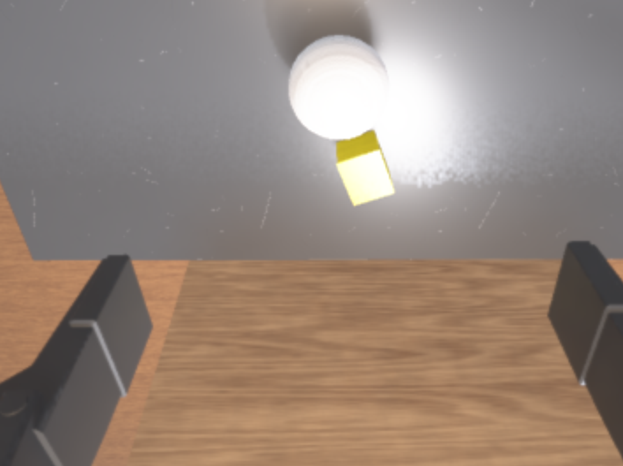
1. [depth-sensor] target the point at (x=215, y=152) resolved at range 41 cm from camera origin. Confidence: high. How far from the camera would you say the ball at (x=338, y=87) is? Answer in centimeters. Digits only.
30.5
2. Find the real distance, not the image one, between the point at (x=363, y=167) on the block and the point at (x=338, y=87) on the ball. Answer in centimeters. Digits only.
8.7
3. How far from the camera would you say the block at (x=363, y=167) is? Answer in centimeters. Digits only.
37.9
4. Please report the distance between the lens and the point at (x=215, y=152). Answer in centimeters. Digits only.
41
